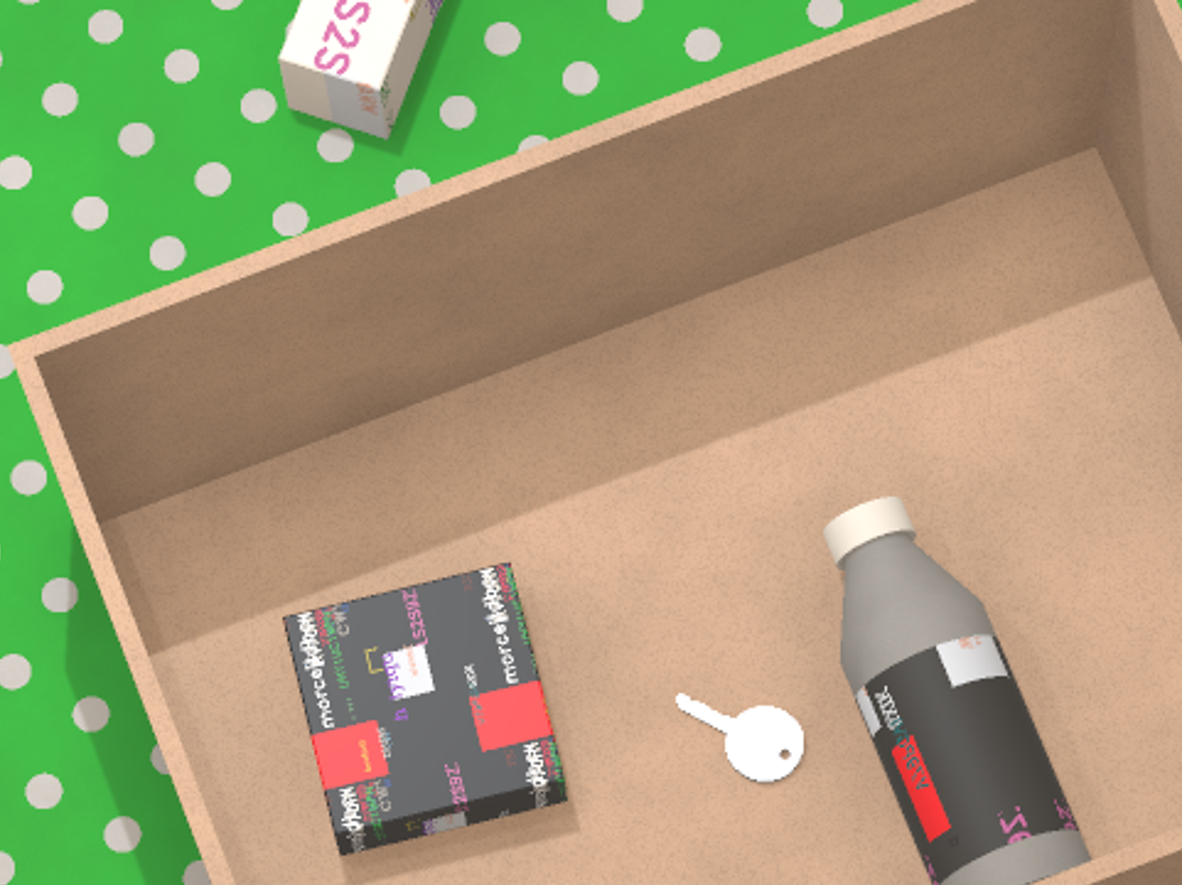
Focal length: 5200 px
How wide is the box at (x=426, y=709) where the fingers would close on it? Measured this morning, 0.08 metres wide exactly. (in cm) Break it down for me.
Physical size = 8.0 cm (from the question)
No estimate is needed, so the answer is 8.0 cm.
